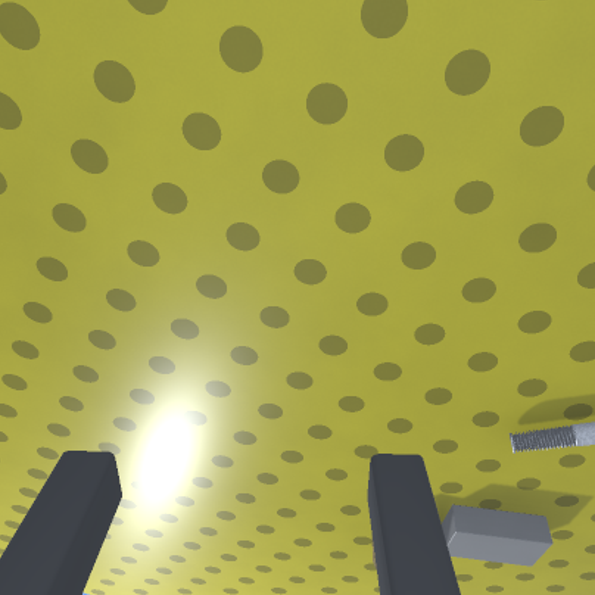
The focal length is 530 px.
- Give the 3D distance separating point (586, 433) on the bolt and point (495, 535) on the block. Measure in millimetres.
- Measured in 3D, the distance from point (586, 433) on the bolt to point (495, 535) on the block is 94 millimetres.
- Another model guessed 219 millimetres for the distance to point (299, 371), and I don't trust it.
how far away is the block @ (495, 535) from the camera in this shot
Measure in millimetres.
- In camera coordinates, the block @ (495, 535) has a depth of 288 millimetres.
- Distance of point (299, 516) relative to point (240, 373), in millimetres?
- The straight-line distance between point (240, 373) and point (299, 516) is 135 millimetres.
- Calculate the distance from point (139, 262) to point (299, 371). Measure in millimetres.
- Between point (139, 262) and point (299, 371), the distance is 85 millimetres.
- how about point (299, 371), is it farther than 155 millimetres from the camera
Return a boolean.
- true
